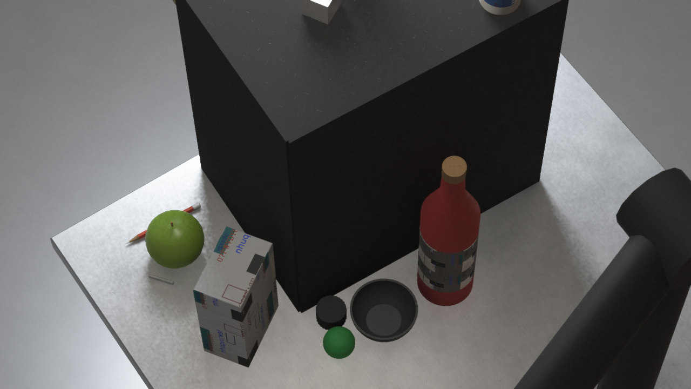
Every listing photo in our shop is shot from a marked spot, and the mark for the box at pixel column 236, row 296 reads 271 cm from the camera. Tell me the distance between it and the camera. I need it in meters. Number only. 2.71
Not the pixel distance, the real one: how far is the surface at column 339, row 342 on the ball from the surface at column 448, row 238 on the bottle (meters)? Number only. 0.26
